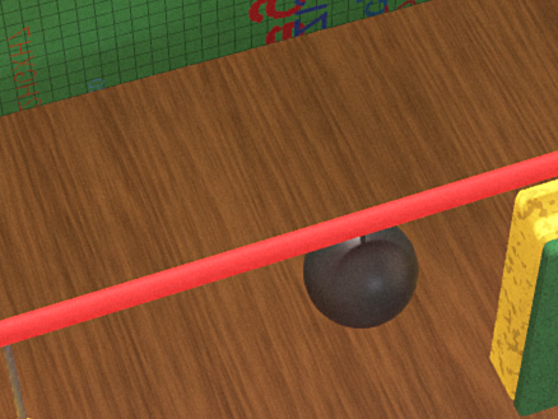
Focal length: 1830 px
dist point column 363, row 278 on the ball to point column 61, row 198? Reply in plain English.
Roughly 26.7cm in a straight line.
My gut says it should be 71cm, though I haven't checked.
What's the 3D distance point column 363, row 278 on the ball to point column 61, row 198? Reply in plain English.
Somewhere around 26.7cm.
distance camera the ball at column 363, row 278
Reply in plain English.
That's 54.3cm.
